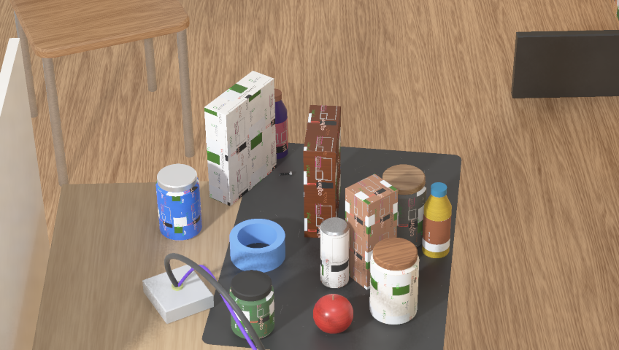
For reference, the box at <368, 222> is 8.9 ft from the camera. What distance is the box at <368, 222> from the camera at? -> 8.9 ft
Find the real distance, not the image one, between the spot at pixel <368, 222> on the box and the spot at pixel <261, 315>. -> 0.8 ft
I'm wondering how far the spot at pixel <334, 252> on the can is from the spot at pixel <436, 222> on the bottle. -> 0.7 ft
